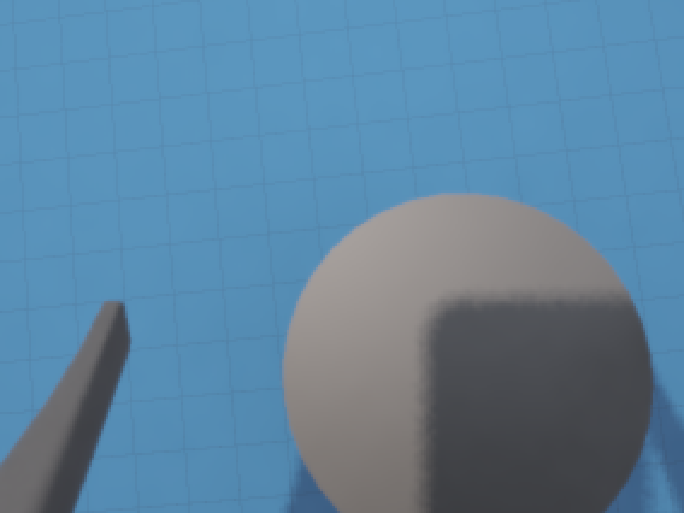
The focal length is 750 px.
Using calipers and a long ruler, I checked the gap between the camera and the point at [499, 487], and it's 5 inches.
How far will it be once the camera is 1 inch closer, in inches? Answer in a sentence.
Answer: That comes to 4 inches.
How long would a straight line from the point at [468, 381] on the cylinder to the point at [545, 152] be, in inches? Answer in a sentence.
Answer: I get 4.6 inches.
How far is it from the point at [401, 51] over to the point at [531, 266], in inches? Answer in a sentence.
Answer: It comes to 4.8 inches.
